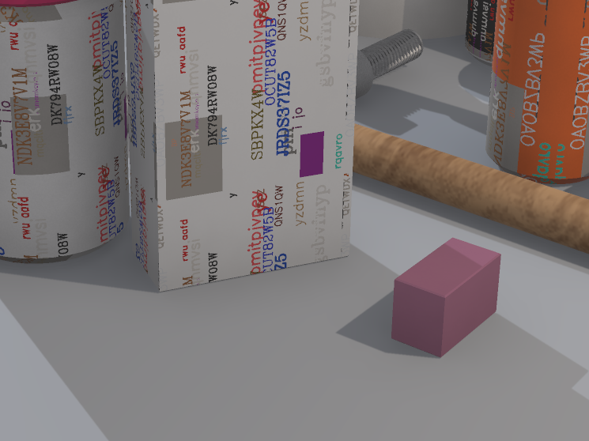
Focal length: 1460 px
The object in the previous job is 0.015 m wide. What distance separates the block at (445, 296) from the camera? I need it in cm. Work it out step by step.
True span: about 3.8 cm
Edges: (418, 262), (473, 329)
Apparent span = sqrt((473 - 418)^2 + (329 - 262)^2) = 87 px
Distance = focal length * true span / apparent span = 1460 * 3.8 / 87 = 63.8 cm
